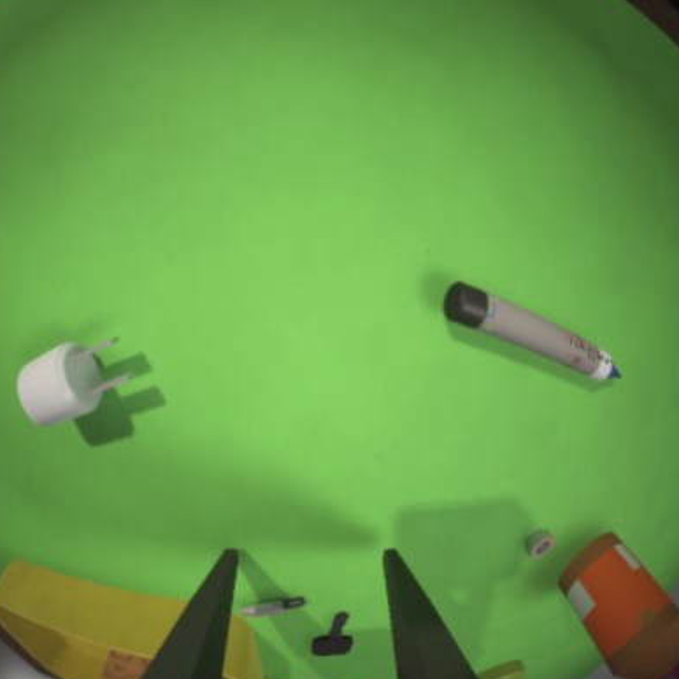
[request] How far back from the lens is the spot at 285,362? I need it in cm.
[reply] 10.8 cm.
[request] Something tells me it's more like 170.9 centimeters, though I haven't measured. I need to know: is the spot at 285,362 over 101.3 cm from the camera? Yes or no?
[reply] no
